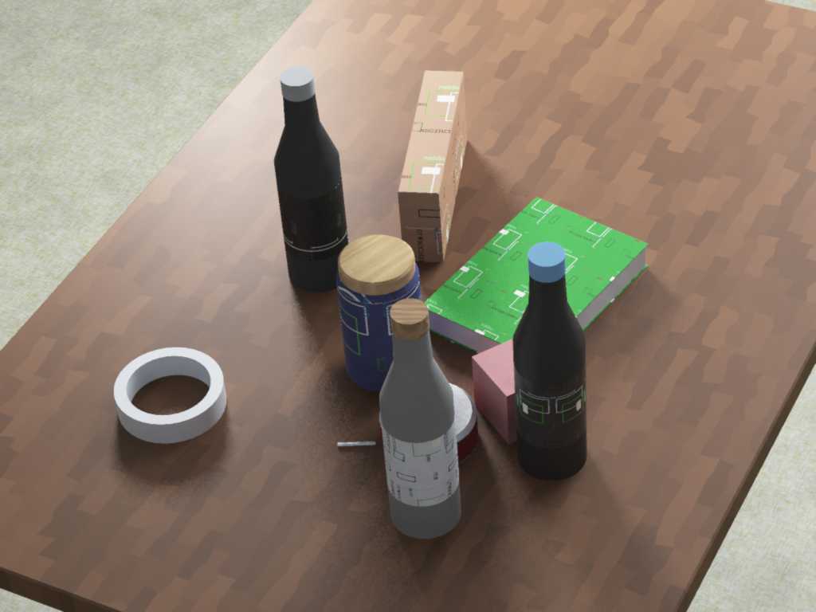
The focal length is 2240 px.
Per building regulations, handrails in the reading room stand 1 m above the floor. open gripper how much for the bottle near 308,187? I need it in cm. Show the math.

Distance ≈ 203.6 cm
Edge pixels: (276, 183), (340, 175)
Apparent span = sqrt((340 - 276)^2 + (183 - 175)^2) = 64 px
Physical span = distance * apparent span / focal length = 203.6 * 64 / 2240 = 5.8 cm
